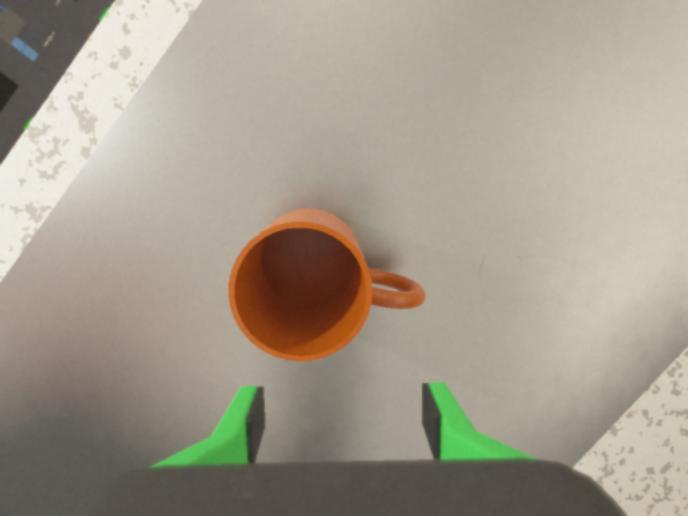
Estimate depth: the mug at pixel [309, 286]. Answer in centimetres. approx. 33.7 centimeters
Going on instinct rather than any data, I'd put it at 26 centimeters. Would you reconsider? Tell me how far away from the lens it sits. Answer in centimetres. approx. 33.7 centimeters
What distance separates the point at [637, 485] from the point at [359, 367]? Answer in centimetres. approx. 24.2 centimeters
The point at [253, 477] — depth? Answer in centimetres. approx. 6.8 centimeters
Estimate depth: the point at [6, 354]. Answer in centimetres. approx. 34.3 centimeters
